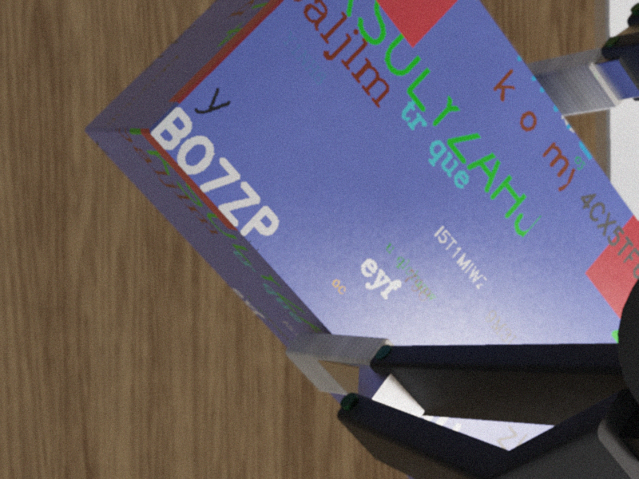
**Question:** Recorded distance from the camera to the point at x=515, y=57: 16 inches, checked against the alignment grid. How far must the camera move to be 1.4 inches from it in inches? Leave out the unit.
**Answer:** 14.6

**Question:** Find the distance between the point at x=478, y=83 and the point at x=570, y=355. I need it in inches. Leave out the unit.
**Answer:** 5.5

